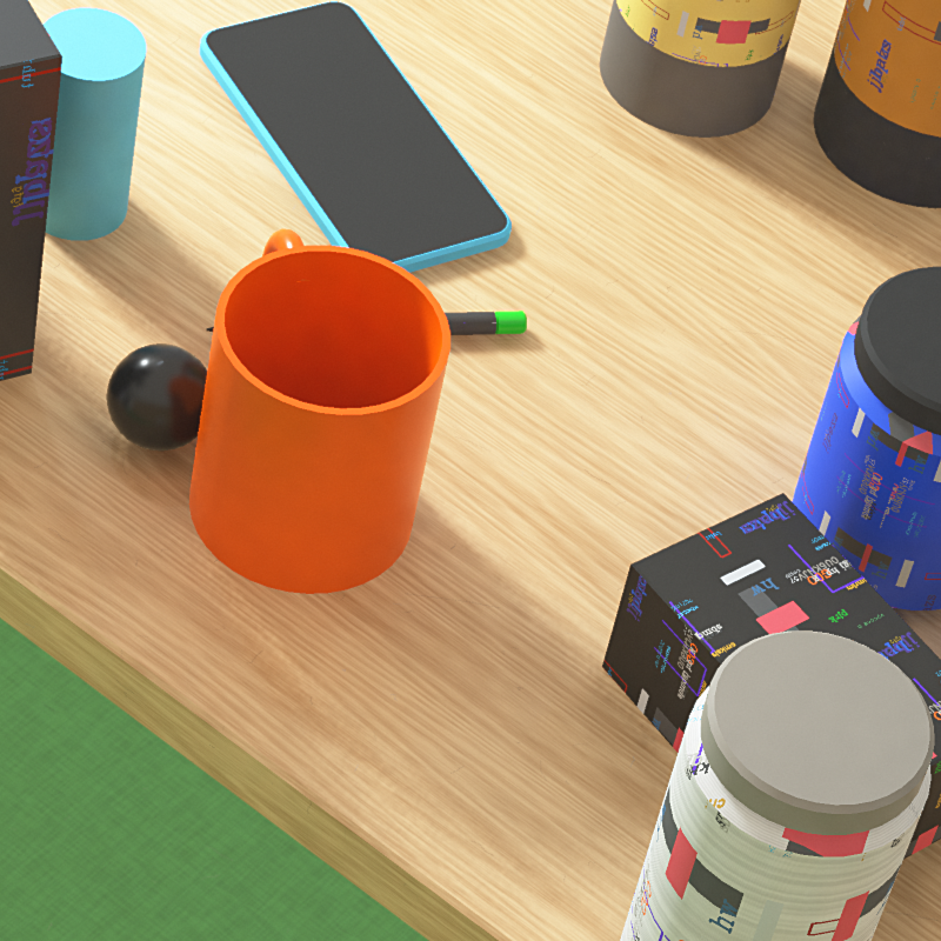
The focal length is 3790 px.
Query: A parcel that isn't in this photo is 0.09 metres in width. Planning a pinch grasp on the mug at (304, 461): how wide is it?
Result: Somewhere near 0.08 metres.
